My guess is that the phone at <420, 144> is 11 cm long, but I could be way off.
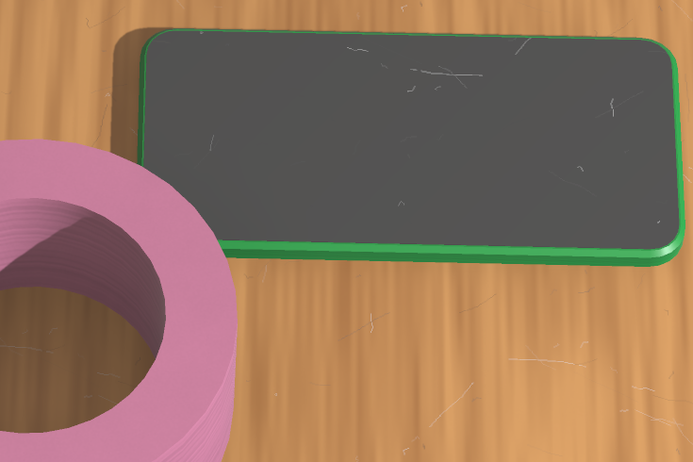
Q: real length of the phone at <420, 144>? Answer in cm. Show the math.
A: Distance ~ 124.4 cm
Edges: (138, 141), (681, 152)
Apparent size = sqrt((681 - 138)**2 + (152 - 141)**2) = 543 px
Focal length ~ 4220 px
Real size = distance * apparent size / focal length = 124.4 * 543 / 4220 = 16.0 cm
